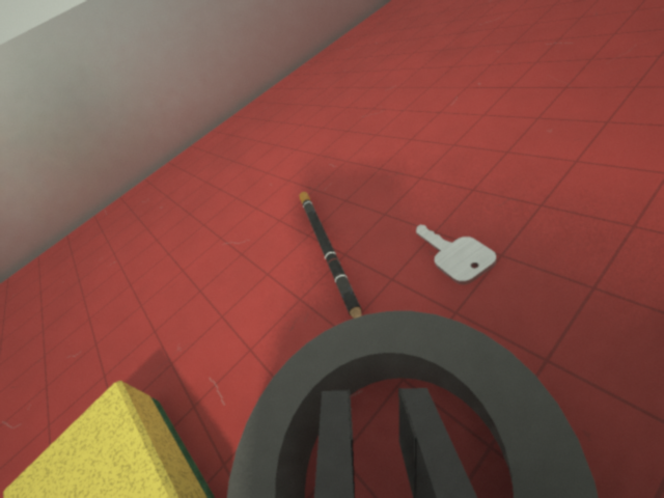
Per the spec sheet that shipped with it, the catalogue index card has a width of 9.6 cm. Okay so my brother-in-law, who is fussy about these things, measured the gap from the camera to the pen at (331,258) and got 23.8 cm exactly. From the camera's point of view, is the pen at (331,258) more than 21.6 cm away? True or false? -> True.
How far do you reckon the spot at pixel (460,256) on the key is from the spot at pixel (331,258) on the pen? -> 8.4 cm.
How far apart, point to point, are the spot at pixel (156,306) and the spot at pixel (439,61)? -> 41.5 cm.
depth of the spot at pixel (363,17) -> 72.3 cm.
